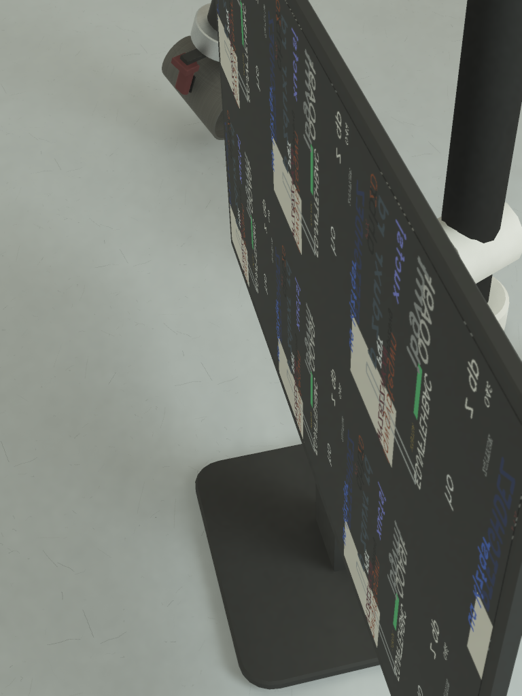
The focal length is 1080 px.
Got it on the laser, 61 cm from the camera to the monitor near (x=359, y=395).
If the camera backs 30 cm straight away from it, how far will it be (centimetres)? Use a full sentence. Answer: That comes to 91 cm.
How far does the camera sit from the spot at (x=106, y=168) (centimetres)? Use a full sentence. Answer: The depth of the spot at (x=106, y=168) is 128.5 cm.
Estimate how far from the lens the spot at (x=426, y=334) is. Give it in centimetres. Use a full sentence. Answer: The distance between the lens and the spot at (x=426, y=334) is 46.5 cm.
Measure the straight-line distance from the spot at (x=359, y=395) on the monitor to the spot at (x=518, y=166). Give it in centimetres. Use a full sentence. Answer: The distance from the spot at (x=359, y=395) on the monitor to the spot at (x=518, y=166) is 73.5 cm.
